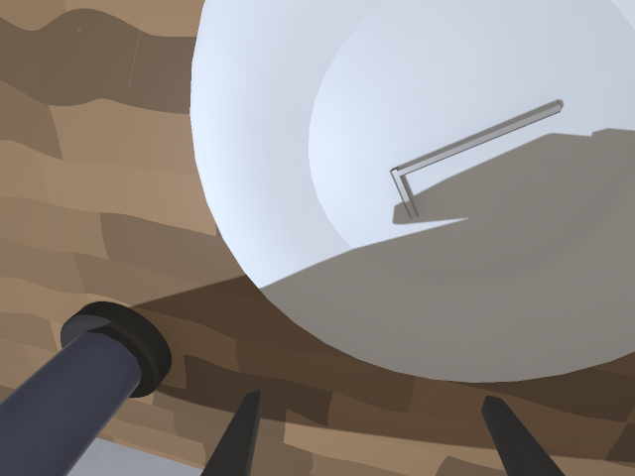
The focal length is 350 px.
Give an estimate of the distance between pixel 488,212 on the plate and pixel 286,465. around 29.7 centimeters
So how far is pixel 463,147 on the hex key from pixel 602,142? around 5.8 centimeters
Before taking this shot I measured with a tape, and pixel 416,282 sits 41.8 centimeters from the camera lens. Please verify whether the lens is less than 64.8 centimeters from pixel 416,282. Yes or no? yes
